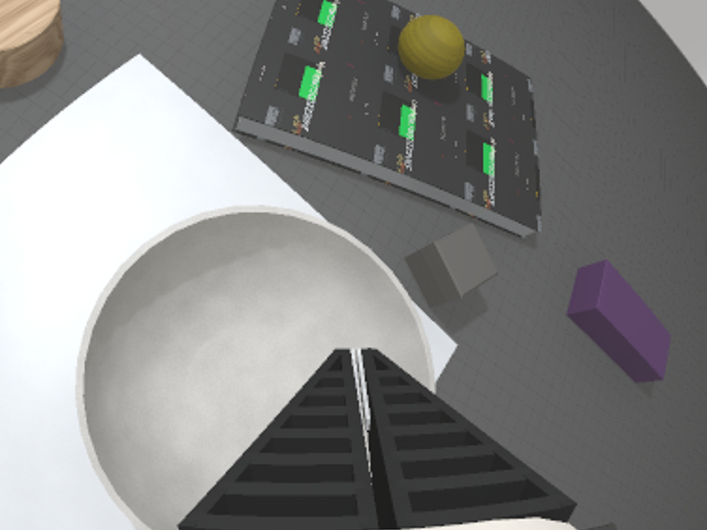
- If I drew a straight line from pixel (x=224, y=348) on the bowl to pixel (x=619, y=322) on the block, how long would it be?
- 27.3 cm
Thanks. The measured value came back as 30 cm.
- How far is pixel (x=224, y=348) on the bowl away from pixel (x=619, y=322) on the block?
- 30 cm
